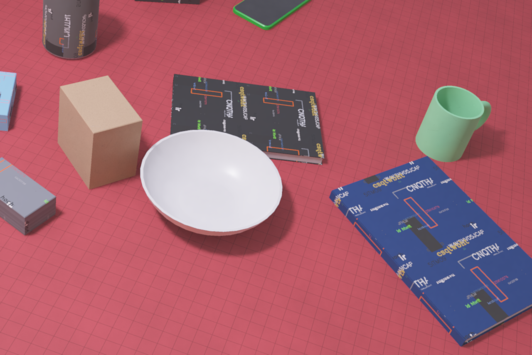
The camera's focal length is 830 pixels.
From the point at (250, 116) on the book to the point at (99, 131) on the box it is 10 inches.
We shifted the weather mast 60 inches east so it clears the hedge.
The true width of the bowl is 7 inches.
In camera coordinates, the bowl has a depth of 40 inches.
